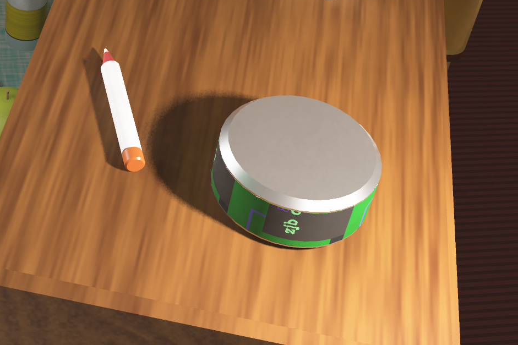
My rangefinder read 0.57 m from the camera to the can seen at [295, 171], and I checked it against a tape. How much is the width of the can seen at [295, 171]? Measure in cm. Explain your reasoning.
Depth ≈ 57.0 cm (from the question)
Edge pixels: (217, 144), (372, 198)
Span in the image = √((372 − 217)² + (198 − 144)²) = 164 px
Focal length ≈ 1130 px
Physical span = depth × span in the image / focal length = 57.0 × 164 / 1130 = 8.3 cm
